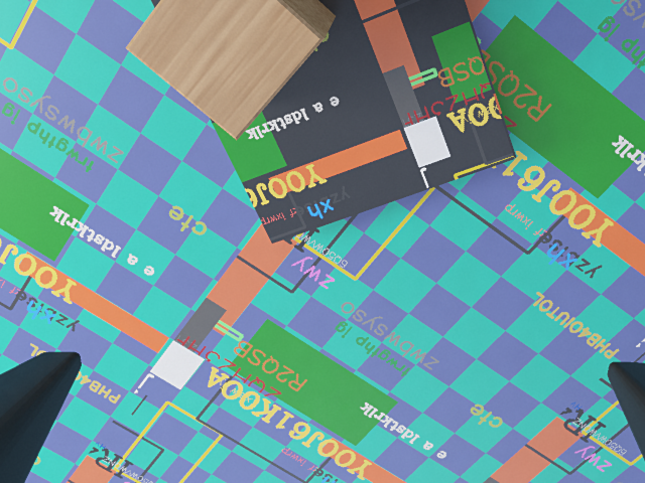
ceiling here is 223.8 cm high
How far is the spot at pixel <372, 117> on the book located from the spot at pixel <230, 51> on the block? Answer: Around 8.1 cm.
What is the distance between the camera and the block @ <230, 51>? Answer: Around 26.6 cm.
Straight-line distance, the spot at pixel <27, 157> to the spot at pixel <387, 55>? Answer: Around 18.3 cm.
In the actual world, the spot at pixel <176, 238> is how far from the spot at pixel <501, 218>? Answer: Around 16.2 cm.
